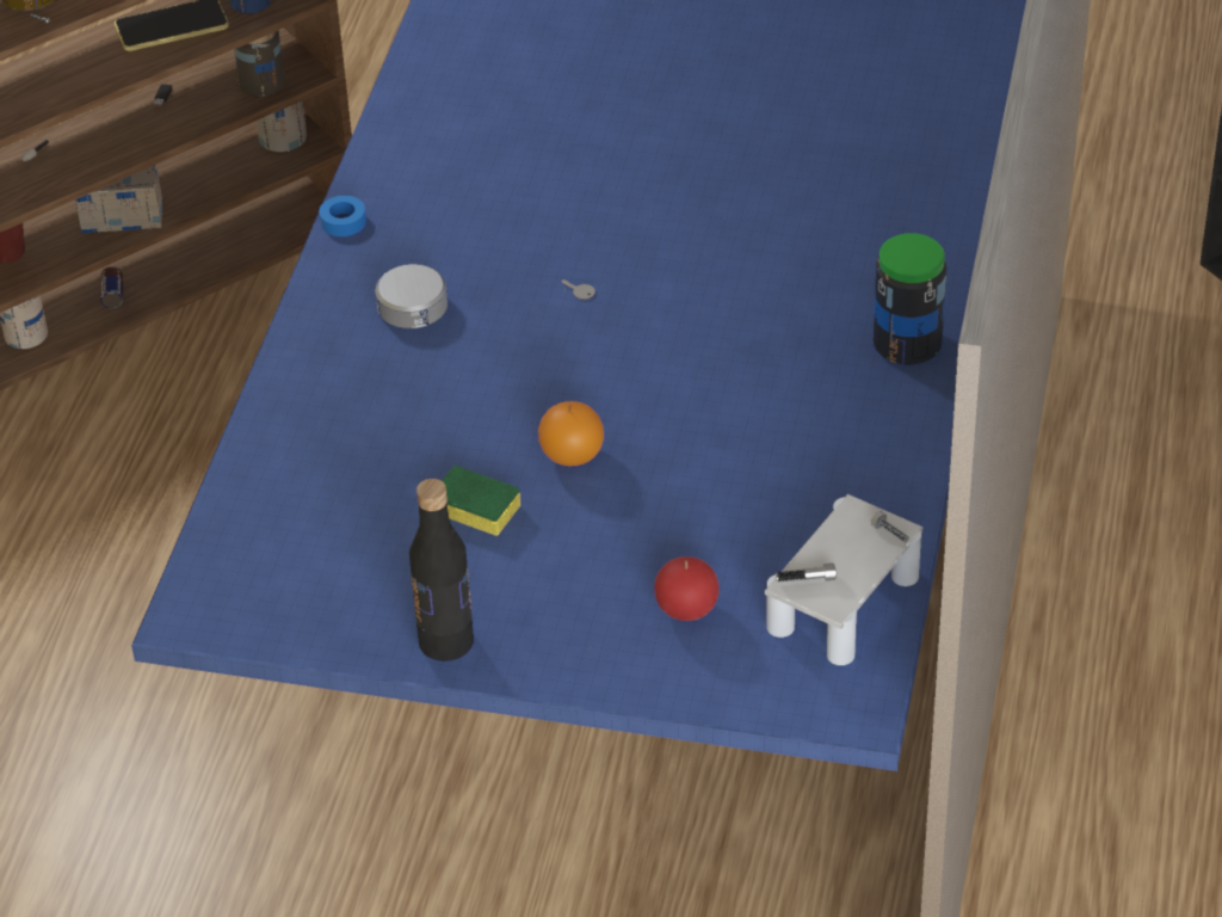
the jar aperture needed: 8 cm
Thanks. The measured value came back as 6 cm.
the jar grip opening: 6 cm
